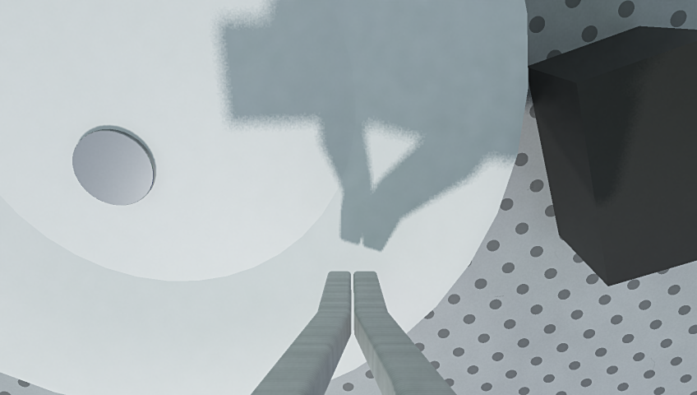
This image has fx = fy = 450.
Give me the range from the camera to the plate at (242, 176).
About 14.3 cm
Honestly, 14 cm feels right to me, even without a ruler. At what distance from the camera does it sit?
About 14.3 cm
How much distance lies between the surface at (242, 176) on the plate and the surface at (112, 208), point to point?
About 4.5 cm
